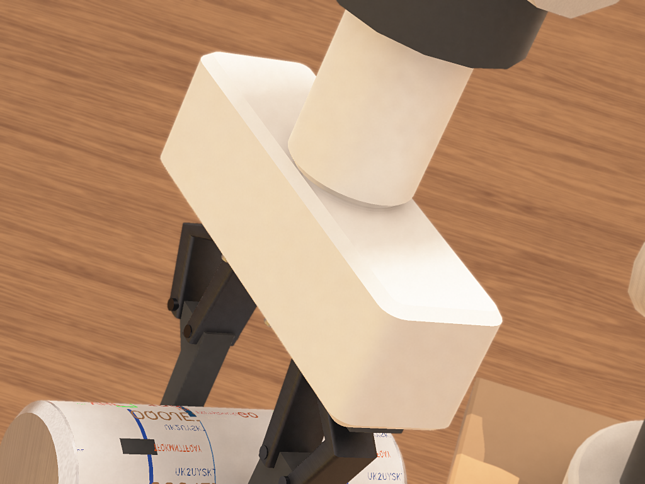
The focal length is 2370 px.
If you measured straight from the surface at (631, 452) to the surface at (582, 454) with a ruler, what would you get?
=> I'd say 30 mm.
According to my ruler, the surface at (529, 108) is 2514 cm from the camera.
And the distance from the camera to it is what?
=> 2514 cm can't be right. It looks like about 2514 mm.
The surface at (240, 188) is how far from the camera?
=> Looks like 747 mm.
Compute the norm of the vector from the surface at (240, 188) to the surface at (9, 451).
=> Estimated: 115 mm.
